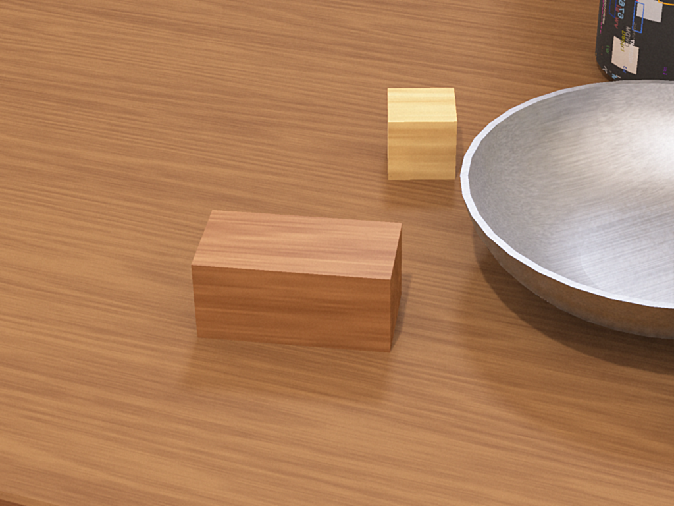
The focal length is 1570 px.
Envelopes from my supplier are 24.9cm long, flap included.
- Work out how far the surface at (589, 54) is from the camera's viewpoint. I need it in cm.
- 81.2cm
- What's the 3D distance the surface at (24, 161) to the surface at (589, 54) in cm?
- 29.3cm
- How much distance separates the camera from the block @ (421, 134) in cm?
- 70.2cm
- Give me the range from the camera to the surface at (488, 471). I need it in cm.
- 55.7cm
